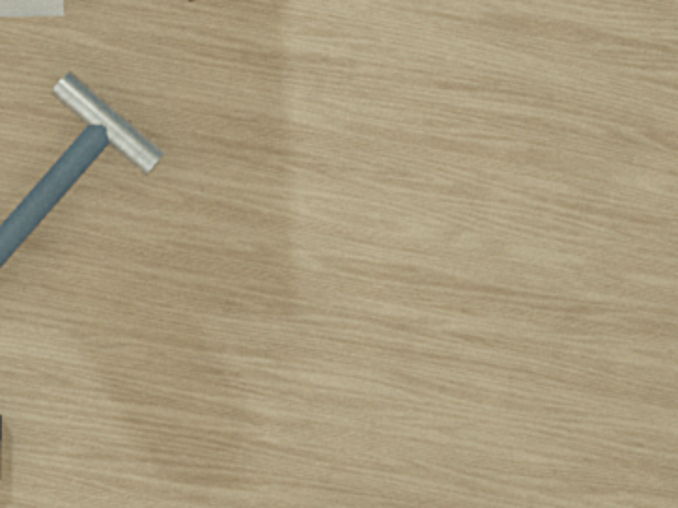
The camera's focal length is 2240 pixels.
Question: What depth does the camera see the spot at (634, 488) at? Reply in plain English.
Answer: 1.98 m, roughly.

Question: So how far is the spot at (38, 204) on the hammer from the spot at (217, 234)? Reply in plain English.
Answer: roughly 0.16 m

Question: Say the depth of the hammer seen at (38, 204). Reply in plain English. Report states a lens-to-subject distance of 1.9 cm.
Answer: 1.9 cm can't be right. It looks like about 1.93 m.

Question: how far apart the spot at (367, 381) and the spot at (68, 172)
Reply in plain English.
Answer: ~0.32 m

